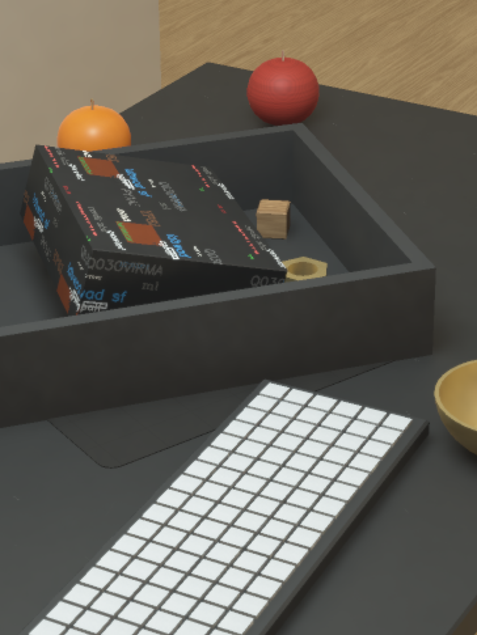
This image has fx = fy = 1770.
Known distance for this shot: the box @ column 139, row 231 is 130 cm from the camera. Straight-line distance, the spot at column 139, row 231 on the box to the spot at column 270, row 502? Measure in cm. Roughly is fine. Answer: I get 27 cm.
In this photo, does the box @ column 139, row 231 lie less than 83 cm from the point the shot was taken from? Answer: No
